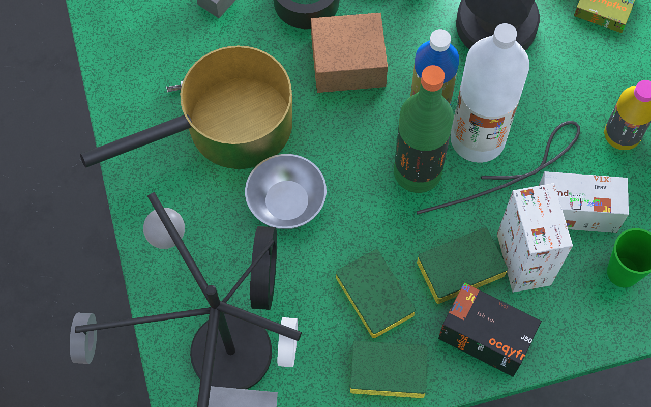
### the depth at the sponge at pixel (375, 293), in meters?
The z-distance from the camera to the sponge at pixel (375, 293) is 1.63 metres.

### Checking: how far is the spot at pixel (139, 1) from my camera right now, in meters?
The camera depth at the spot at pixel (139, 1) is 1.86 metres.

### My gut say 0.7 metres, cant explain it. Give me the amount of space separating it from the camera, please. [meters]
The spot at pixel (139, 1) is at a depth of 1.86 metres.

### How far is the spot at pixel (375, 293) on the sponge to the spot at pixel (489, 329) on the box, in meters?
Going straight from the spot at pixel (375, 293) on the sponge to the spot at pixel (489, 329) on the box covers 0.18 metres.

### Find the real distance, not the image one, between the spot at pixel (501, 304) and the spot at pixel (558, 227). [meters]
Measured in 3D, the distance from the spot at pixel (501, 304) to the spot at pixel (558, 227) is 0.14 metres.

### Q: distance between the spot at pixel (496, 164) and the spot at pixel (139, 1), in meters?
In the real scene, the spot at pixel (496, 164) and the spot at pixel (139, 1) are separated by 0.66 metres, point to point.

